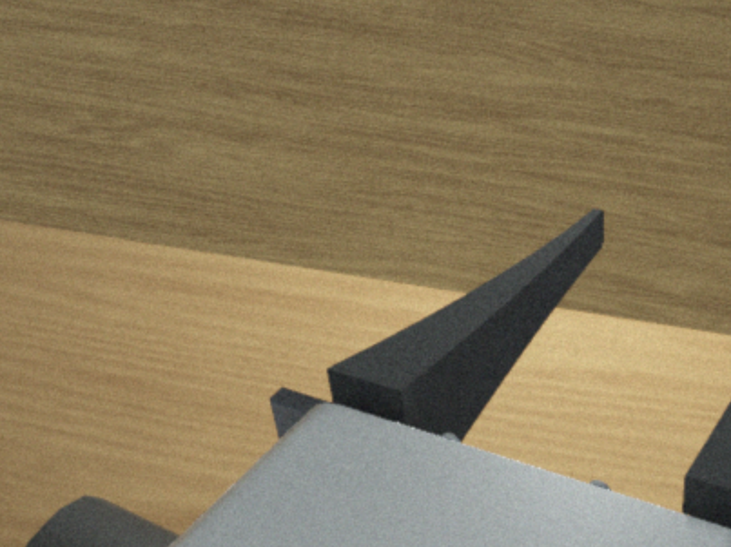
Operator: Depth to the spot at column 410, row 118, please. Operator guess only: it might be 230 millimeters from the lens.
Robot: 1572 millimeters.
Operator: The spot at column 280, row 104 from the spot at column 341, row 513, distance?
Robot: 1463 millimeters.
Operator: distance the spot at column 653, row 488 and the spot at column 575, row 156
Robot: 1025 millimeters.
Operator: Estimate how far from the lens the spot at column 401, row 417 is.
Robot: 216 millimeters.
